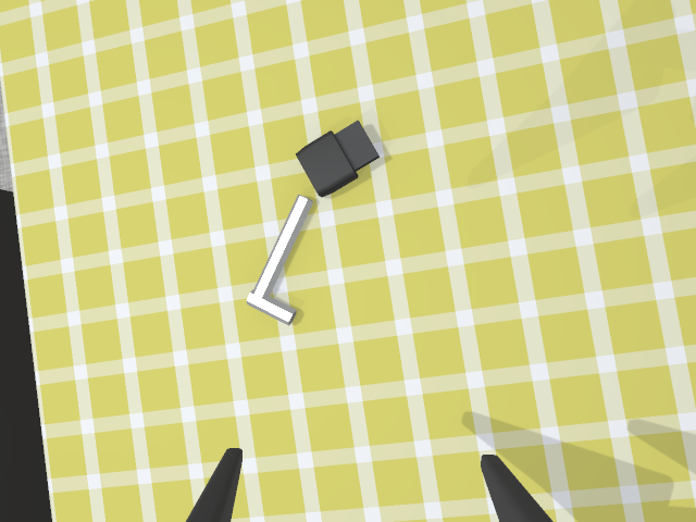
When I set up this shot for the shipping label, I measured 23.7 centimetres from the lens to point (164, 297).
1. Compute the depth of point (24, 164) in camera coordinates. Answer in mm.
~249 mm
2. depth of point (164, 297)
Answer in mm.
237 mm
